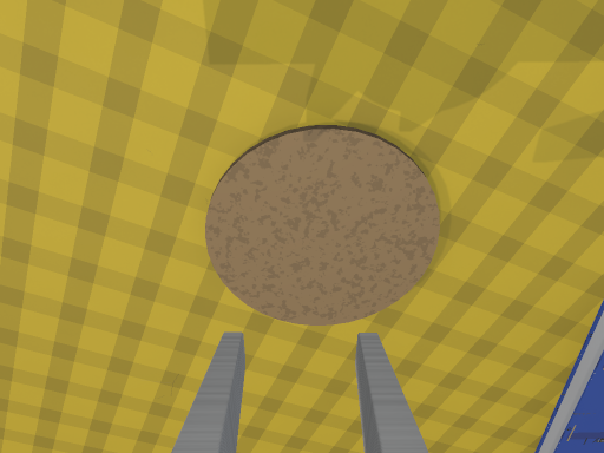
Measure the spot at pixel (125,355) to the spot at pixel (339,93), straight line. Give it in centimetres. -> ~15.8 cm
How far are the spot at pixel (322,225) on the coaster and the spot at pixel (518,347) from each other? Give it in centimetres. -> ~12.2 cm
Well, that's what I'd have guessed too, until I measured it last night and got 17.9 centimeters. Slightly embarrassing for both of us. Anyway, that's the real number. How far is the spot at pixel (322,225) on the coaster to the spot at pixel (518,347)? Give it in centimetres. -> 17.9 cm
